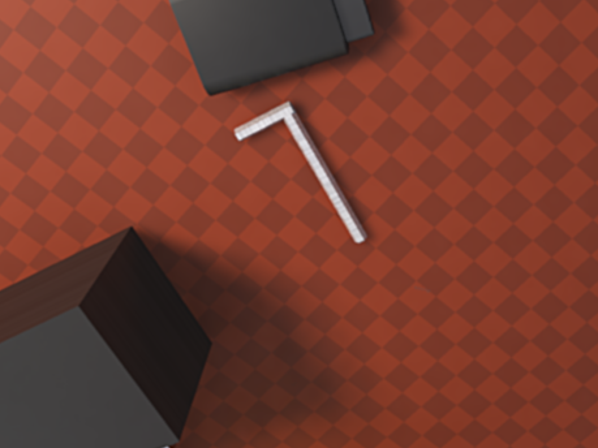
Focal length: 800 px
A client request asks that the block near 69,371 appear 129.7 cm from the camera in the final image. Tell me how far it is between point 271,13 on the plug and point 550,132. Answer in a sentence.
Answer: As the crow flies, point 271,13 on the plug to point 550,132 is 8.2 cm.
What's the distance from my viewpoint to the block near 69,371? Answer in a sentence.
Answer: The distance between the lens and the block near 69,371 is 20.3 cm.
